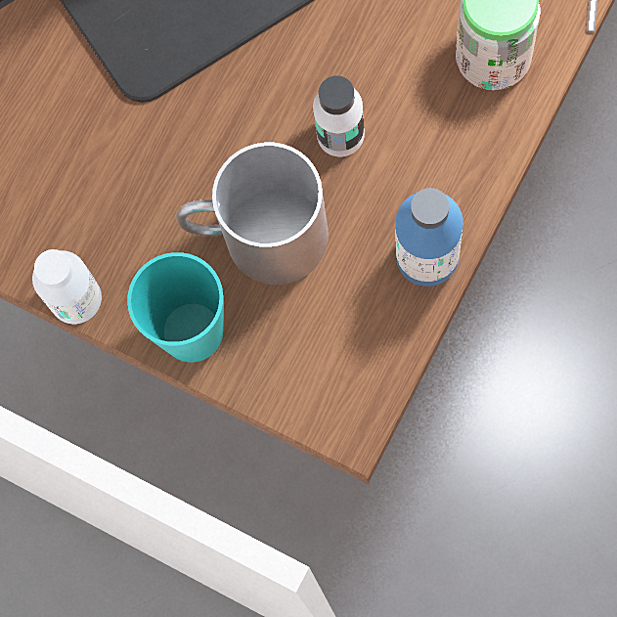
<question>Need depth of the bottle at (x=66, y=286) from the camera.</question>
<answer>1.4 m</answer>
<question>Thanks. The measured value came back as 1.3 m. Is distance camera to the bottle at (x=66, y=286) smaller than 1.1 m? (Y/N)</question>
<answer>N</answer>
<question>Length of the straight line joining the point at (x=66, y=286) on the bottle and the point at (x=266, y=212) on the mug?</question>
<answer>0.2 m</answer>
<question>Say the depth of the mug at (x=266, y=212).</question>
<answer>1.4 m</answer>
